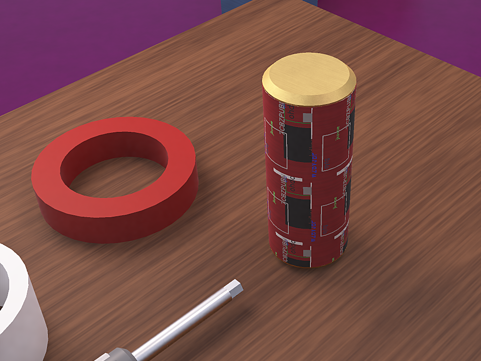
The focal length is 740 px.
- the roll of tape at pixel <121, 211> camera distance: 49 centimetres
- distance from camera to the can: 42 centimetres
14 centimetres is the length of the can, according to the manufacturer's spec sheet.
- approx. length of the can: 14 centimetres
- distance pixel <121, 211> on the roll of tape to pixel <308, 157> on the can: 15 centimetres
